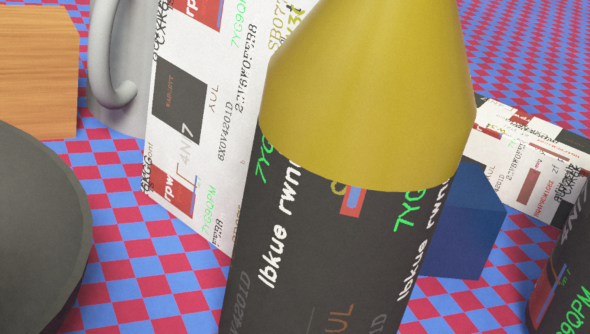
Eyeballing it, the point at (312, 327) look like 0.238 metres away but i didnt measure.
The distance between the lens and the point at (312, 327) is 0.212 metres.
